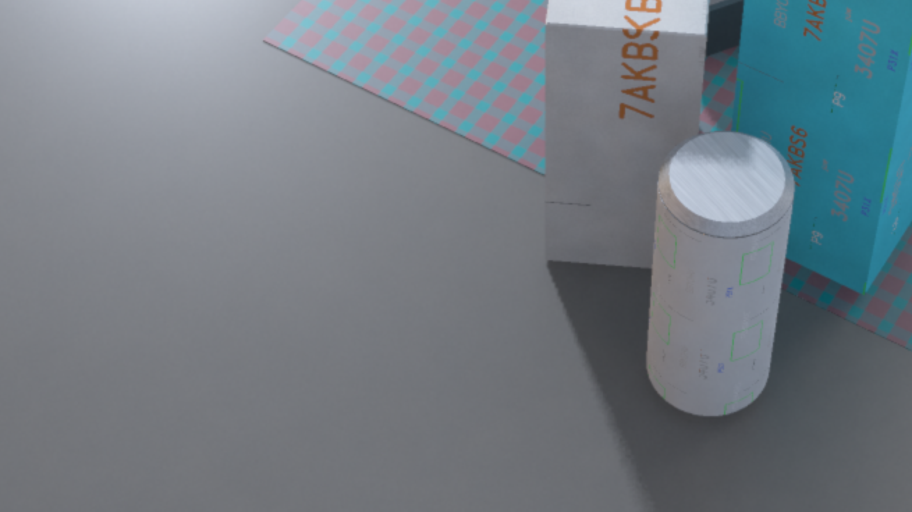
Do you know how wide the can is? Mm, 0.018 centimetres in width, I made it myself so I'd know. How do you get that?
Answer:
0.018 centimetres can't be right, so I'll go by the picture.
Depth ≈ 84.5 cm
Opposite edges: (653, 265), (780, 282)
Size in pixels = sqrt((780 - 653)^2 + (282 - 265)^2) = 128 px
Focal length ≈ 2120 px
Real size = depth * size in pixels / focal length = 84.5 * 128 / 2120 = 5.1 cm
